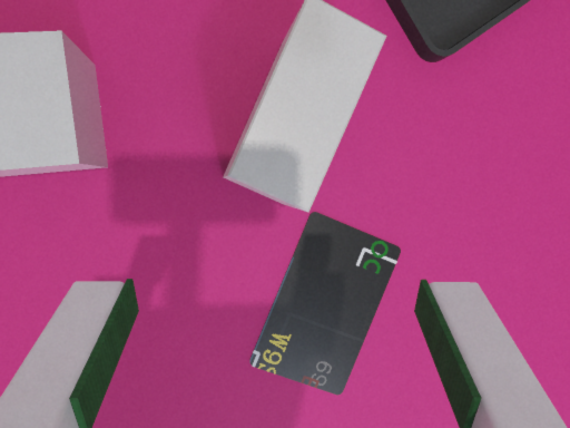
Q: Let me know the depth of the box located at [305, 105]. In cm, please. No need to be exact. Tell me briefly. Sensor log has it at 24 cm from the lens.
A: The depth is 24 cm.
